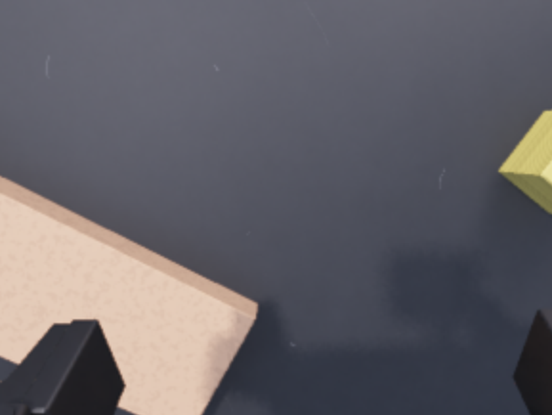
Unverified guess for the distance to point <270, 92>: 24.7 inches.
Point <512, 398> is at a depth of 8.9 inches.
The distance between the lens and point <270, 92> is 8.1 inches.
